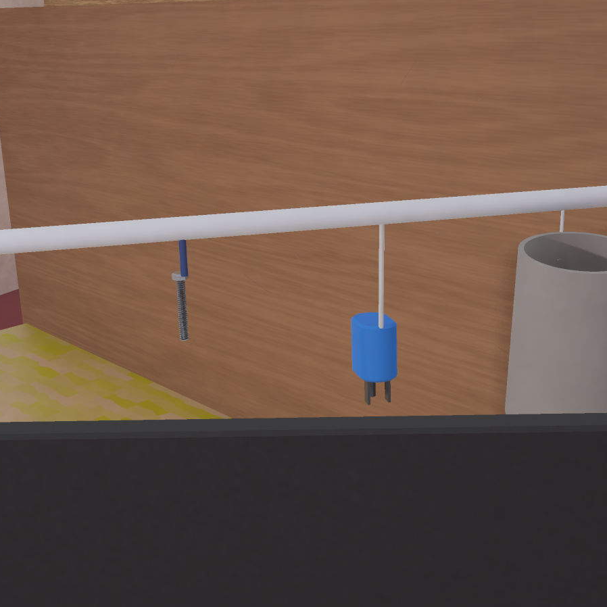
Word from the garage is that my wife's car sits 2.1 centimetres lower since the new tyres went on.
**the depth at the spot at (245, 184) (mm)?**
Maybe 1046 millimetres.

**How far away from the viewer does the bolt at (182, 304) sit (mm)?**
482 millimetres from the camera.

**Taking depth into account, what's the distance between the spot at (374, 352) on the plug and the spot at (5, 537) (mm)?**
About 333 millimetres, straight-line.

